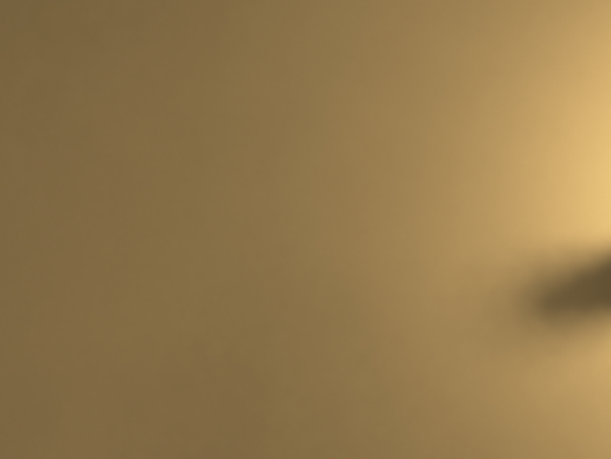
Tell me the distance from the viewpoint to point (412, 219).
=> 301 millimetres
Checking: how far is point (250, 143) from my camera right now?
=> 307 millimetres
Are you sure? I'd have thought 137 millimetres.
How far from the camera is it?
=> 307 millimetres
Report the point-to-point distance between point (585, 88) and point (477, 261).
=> 97 millimetres
